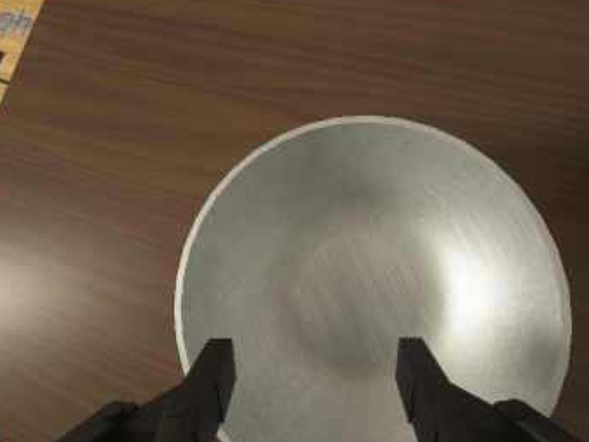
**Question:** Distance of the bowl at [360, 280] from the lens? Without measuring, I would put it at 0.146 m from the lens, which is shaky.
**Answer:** The distance from the camera to the bowl at [360, 280] is 0.164 m.

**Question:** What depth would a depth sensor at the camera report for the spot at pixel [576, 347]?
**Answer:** The depth of the spot at pixel [576, 347] is 0.139 m.

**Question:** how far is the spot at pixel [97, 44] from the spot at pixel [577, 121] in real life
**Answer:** Measured point to point, the spot at pixel [577, 121] and the spot at pixel [97, 44] are 0.298 m apart.

